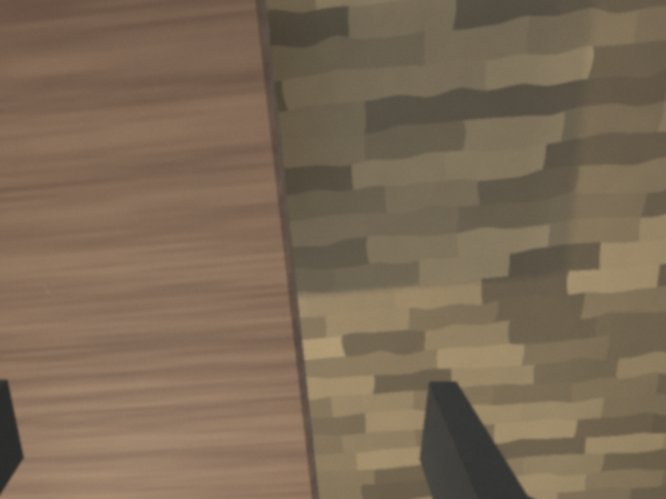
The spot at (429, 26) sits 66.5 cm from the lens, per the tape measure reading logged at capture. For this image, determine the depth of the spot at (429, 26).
66.5 cm
